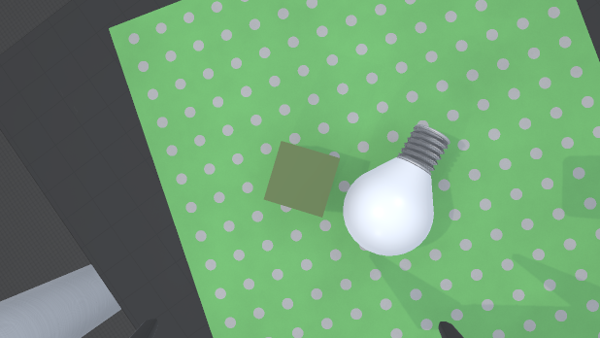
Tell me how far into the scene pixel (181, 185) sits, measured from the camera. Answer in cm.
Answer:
Its depth is about 27.6 centimetres.
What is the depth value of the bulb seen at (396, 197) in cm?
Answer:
21.2 centimetres, roughly.
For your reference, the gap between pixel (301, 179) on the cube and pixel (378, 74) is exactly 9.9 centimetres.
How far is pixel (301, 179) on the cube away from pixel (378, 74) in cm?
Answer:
9.9 centimetres, as you mentioned.
